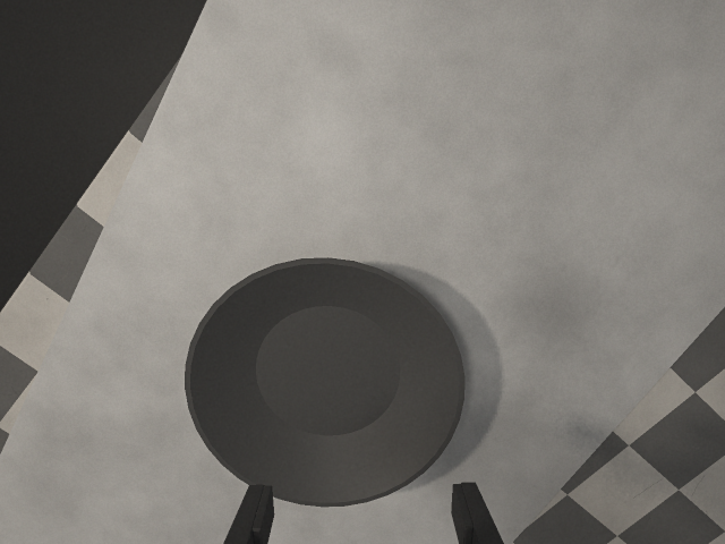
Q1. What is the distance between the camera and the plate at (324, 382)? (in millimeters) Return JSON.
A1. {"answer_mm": 256}

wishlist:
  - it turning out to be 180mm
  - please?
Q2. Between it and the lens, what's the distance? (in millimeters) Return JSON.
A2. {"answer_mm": 256}

